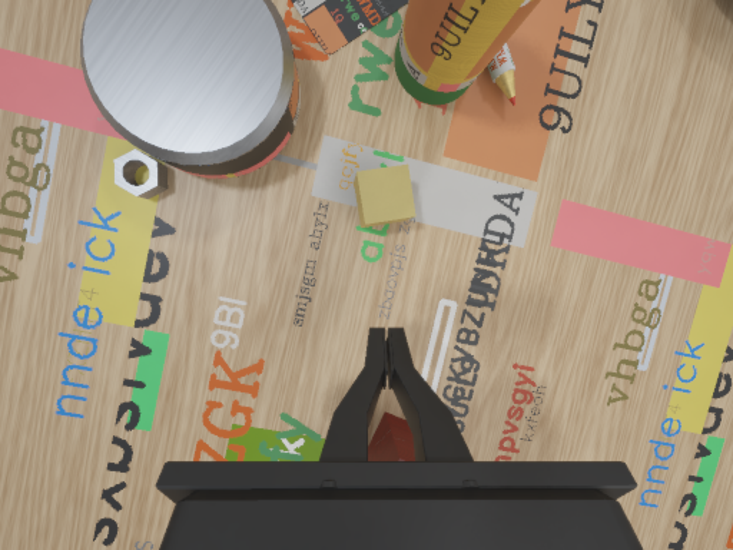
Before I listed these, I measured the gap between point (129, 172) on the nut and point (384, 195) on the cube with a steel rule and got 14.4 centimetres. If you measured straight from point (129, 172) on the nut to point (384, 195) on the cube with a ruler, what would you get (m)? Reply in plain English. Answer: It's 0.144 meters.
